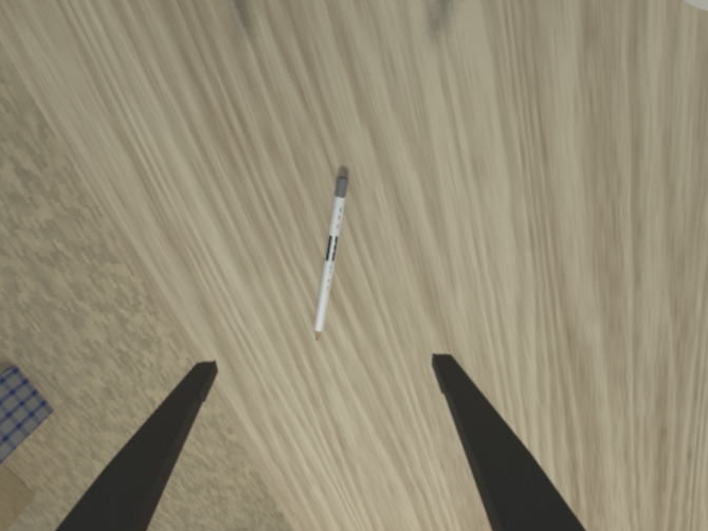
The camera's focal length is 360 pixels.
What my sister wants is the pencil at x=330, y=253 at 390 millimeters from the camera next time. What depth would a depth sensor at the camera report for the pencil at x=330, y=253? 284 millimeters
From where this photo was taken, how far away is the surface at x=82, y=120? 252 millimeters
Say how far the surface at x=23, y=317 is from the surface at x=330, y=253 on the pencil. 1583 millimeters
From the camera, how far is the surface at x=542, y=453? 382 millimeters
